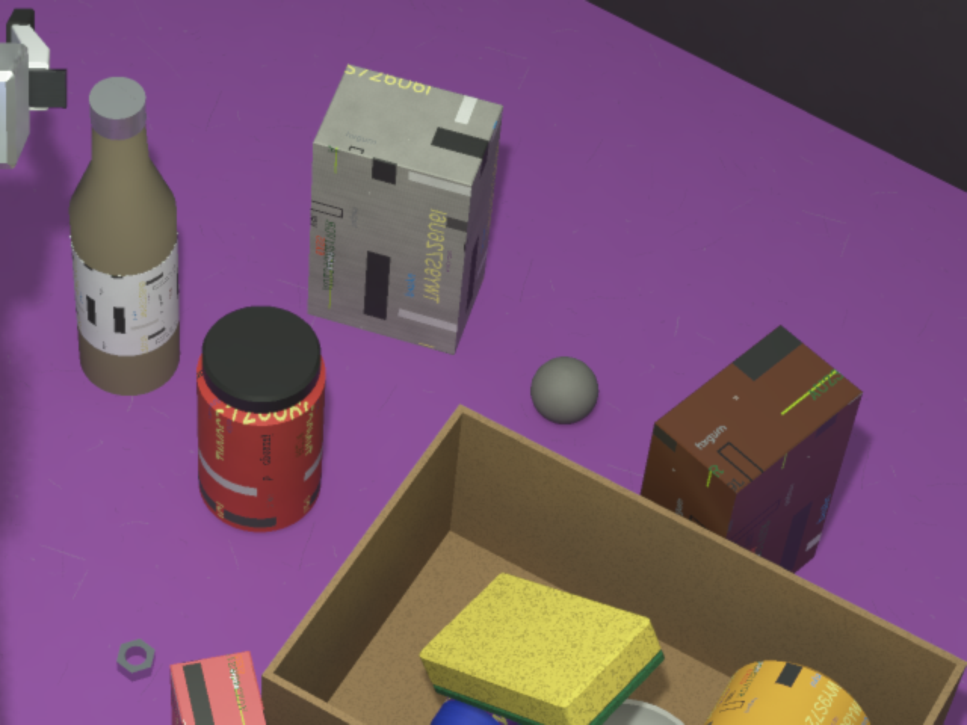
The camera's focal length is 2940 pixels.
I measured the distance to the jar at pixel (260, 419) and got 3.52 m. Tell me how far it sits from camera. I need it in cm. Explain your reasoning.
Distance from the camera: about 352.0 cm (from the question)
Answer: 352.0 cm
